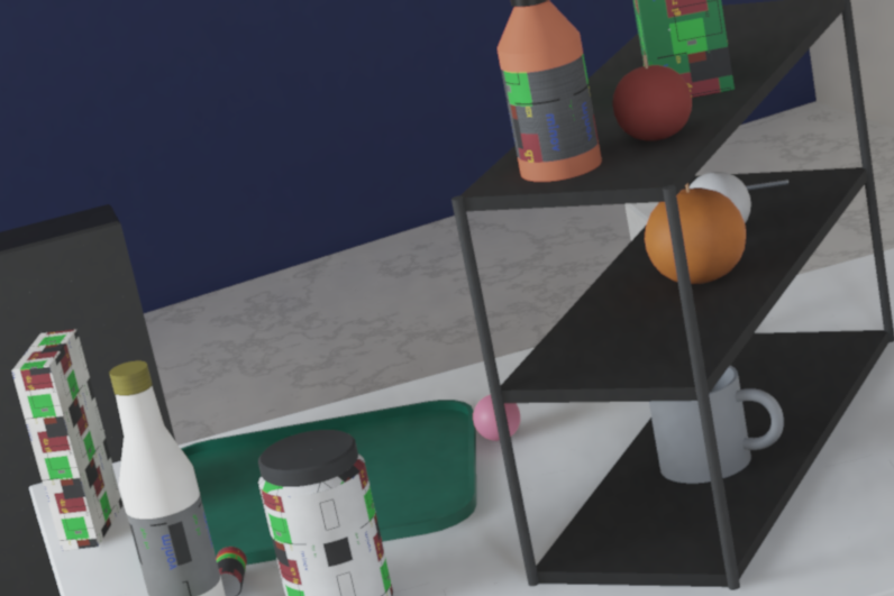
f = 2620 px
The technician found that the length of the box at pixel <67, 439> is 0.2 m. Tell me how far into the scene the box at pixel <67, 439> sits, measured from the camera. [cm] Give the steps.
True span = 20.0 cm (your figure)
Opposite edges: (40, 335), (96, 546)
Apparent span = sqrt((96 - 40)**2 + (546 - 335)**2) = 218 px
Distance from the camera = focal length * true span / apparent span = 2620 * 20.0 / 218 = 240.4 cm
